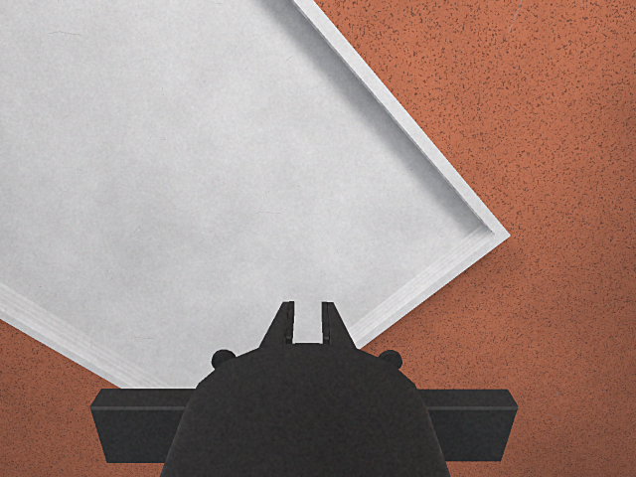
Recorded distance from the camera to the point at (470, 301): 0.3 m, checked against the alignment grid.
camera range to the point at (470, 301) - 0.3 m.
